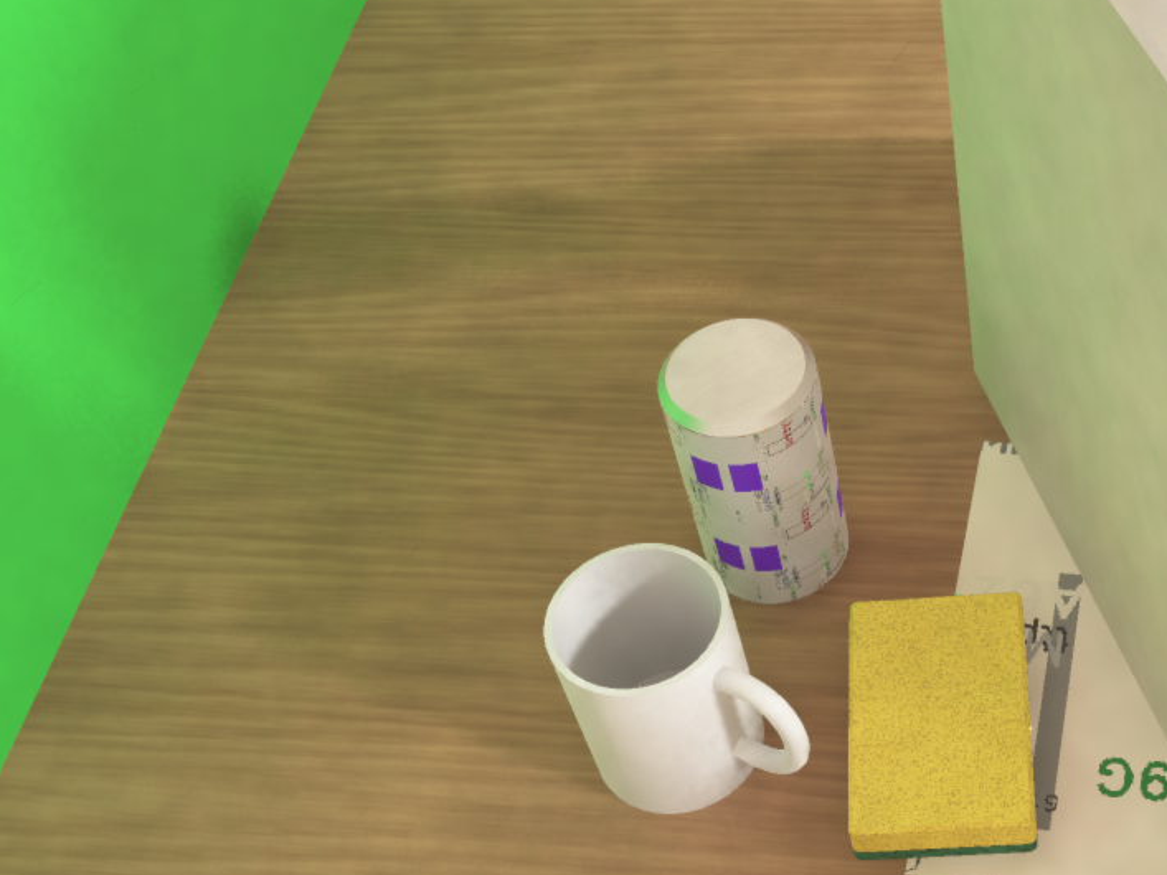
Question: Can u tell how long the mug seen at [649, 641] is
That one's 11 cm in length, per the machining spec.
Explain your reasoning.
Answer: Actual span ≈ 11.0 cm (given)
There's nothing to calculate: the length is 11.0 cm.
